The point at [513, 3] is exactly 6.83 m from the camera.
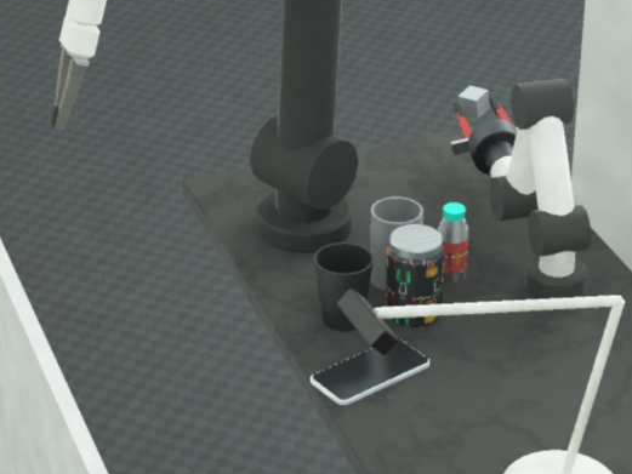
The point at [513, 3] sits 6.83 m from the camera.
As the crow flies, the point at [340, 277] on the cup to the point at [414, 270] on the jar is 0.12 m.
